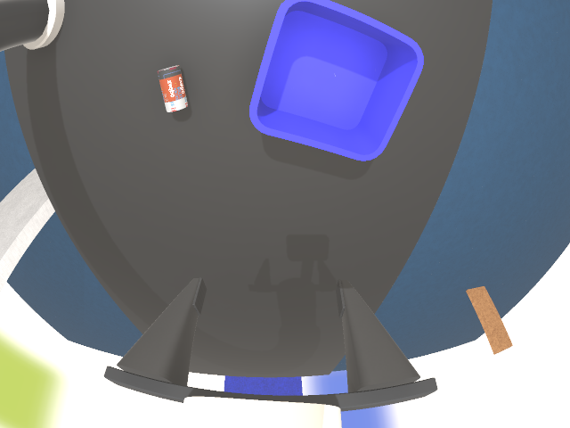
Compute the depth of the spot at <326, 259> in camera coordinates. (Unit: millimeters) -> 449 mm
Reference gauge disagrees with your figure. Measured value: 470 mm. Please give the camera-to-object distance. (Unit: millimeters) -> 470 mm
